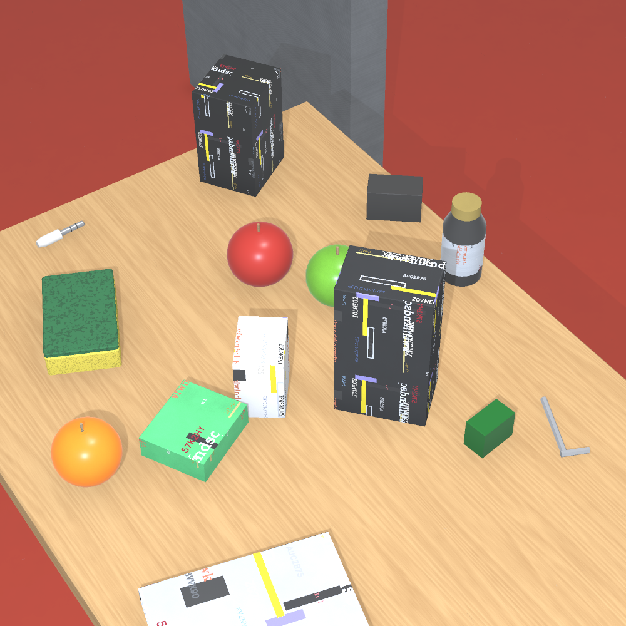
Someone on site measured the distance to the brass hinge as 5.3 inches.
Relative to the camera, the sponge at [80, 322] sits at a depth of 53.4 inches.
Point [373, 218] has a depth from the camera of 59.3 inches.
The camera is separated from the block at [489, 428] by 49.2 inches.
